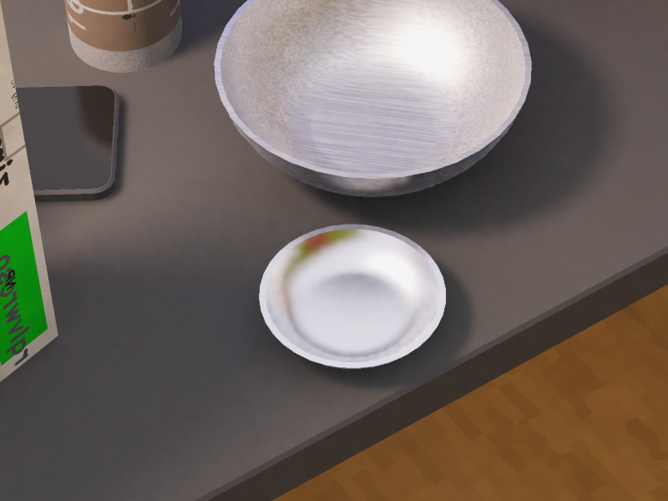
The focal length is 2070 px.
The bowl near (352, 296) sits 96 cm from the camera.
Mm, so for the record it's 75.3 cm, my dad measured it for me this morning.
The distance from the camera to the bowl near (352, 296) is 75.3 cm.
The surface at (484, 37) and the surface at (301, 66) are 7.4 cm apart.
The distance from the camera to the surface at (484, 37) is 81.2 cm.
